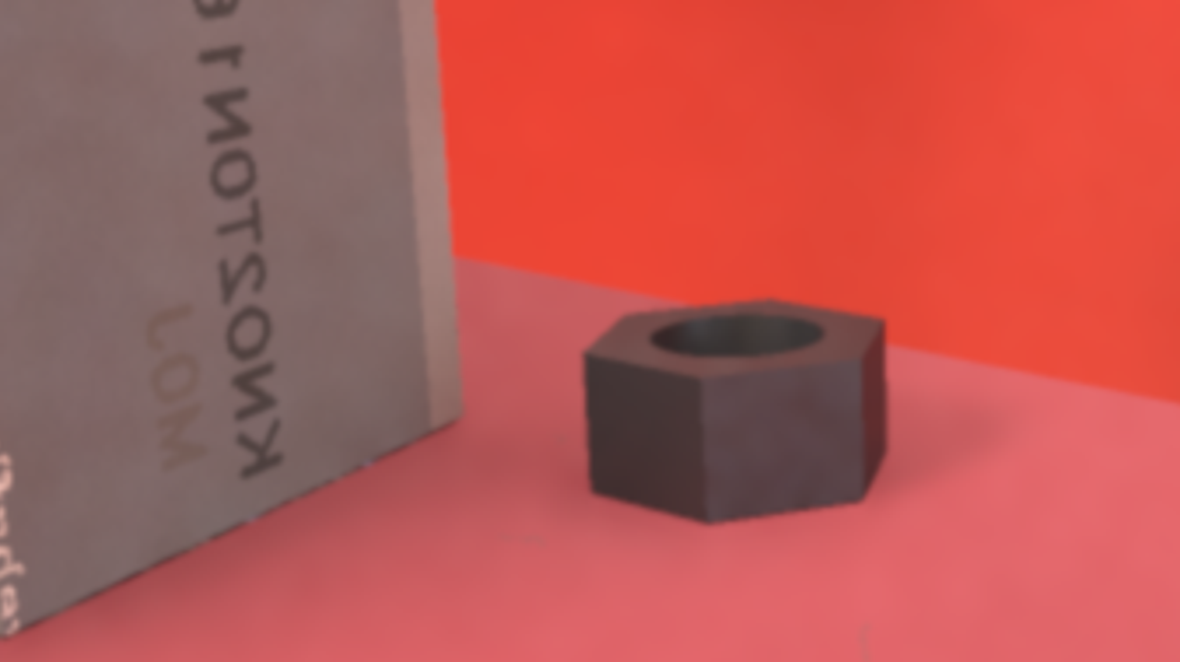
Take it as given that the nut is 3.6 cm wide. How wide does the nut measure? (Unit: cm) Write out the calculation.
Physical size ≈ 3.6 cm, as given
So the width is 3.6 cm.
